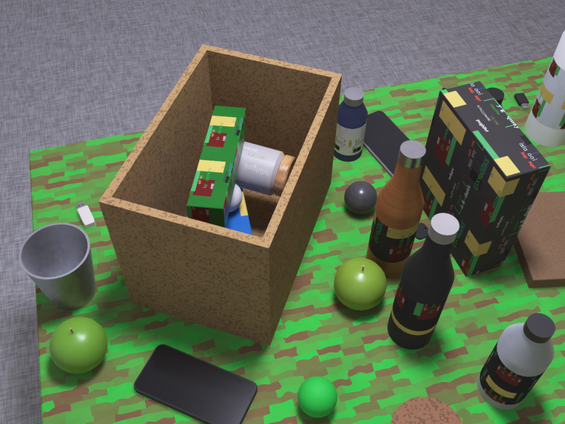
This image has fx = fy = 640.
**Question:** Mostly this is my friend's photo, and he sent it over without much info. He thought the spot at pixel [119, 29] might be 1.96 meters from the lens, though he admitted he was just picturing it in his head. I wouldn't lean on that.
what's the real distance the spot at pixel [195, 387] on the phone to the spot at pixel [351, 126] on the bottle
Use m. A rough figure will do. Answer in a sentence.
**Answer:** The 3D distance between the spot at pixel [195, 387] on the phone and the spot at pixel [351, 126] on the bottle comes to 0.45 meters.

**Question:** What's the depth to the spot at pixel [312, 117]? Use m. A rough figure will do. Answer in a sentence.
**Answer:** The spot at pixel [312, 117] sits 0.92 meters from the camera.

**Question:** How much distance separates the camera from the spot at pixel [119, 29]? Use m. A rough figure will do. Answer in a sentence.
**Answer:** The spot at pixel [119, 29] sits 2.37 meters from the camera.

